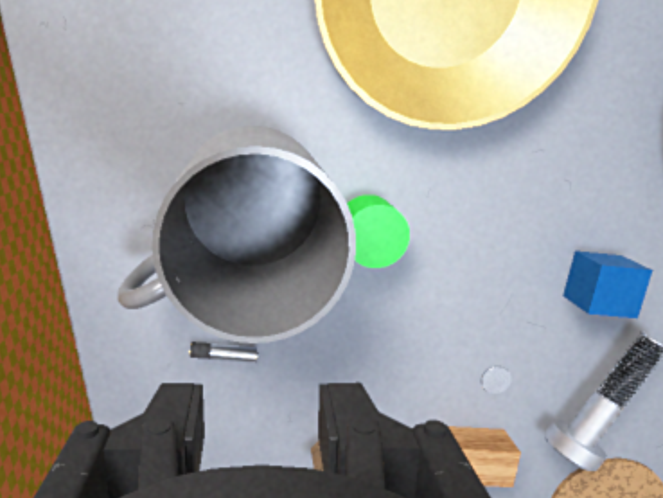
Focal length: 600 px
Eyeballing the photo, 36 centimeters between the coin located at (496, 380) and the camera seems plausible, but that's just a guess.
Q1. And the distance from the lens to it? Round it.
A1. 43 centimeters.

